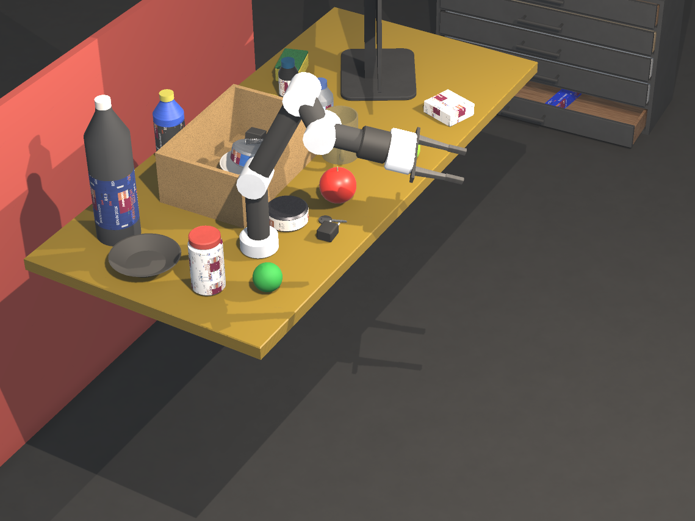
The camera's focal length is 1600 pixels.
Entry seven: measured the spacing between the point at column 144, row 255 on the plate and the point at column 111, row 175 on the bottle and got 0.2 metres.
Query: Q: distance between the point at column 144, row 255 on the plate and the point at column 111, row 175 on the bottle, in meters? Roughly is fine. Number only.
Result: 0.2
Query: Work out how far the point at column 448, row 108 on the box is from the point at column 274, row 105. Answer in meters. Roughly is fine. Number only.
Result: 0.4
